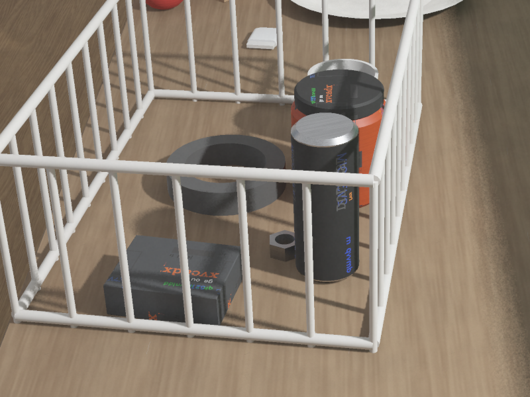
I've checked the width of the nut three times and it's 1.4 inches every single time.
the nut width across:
1.4 inches.
